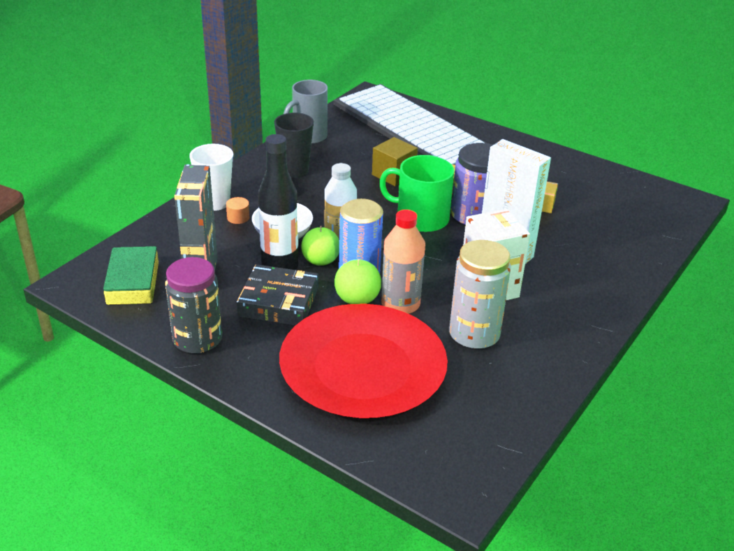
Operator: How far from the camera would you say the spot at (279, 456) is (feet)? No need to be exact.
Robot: 7 ft
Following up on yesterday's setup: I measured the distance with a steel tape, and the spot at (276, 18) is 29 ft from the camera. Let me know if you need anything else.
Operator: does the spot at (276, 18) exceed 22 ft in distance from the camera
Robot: Yes
